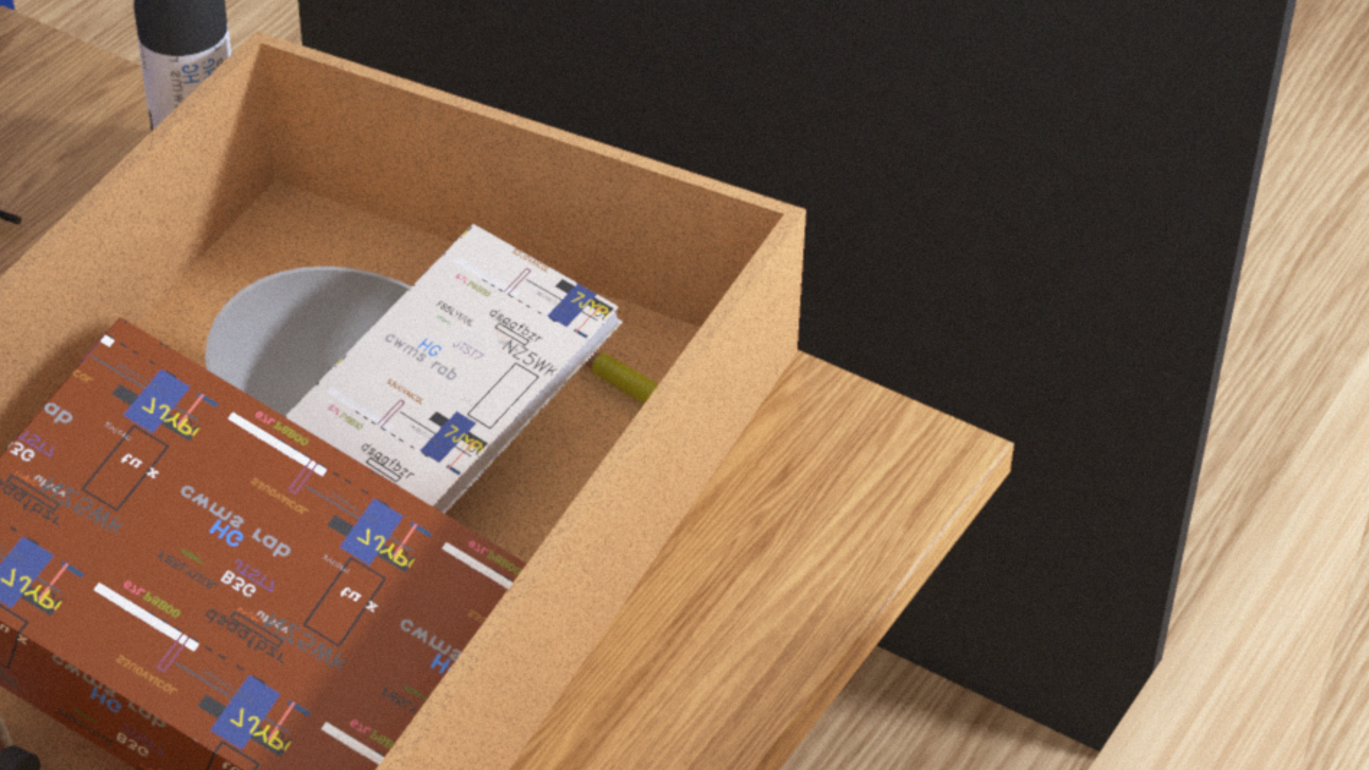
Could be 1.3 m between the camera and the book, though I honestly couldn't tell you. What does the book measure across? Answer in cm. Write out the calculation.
Distance from the camera ~ 164.3 cm
Opposite edges: (366, 464), (548, 267)
Size in pixels = sqrt((548 - 366)**2 + (464 - 267)**2) = 268 px
Focal length ~ 2760 px
Actual size = distance from the camera * size in pixels / focal length = 164.3 * 268 / 2760 = 16.0 cm
